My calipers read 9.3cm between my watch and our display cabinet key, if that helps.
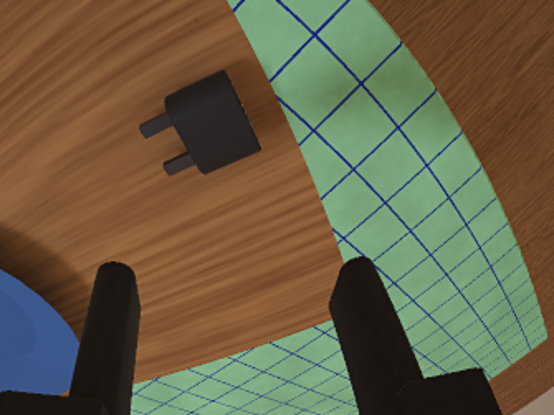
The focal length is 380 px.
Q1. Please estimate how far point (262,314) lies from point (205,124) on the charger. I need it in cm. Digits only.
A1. 15.7

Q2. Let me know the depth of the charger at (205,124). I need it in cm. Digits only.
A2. 15.2

